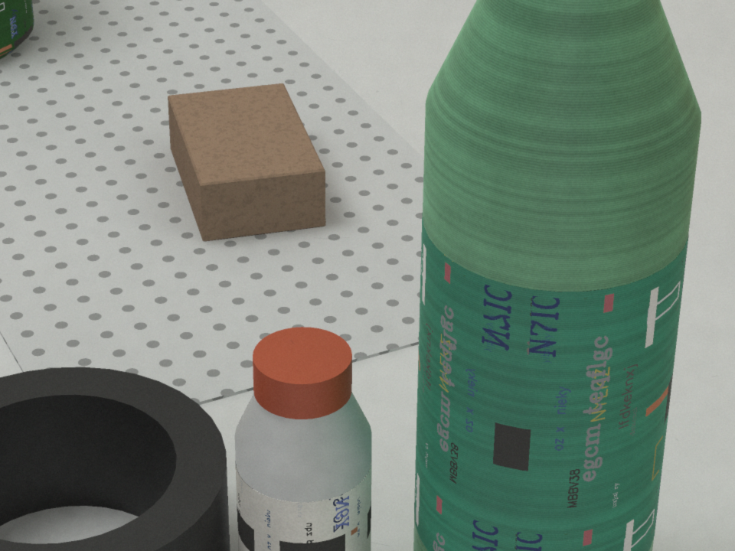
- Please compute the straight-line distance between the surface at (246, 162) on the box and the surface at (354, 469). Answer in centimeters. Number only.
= 25.8
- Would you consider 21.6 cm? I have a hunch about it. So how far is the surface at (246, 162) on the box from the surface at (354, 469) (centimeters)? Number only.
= 25.8
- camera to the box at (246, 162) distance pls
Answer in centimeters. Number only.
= 82.6
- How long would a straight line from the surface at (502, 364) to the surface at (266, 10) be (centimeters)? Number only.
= 51.1
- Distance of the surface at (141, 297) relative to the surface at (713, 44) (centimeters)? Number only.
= 35.8
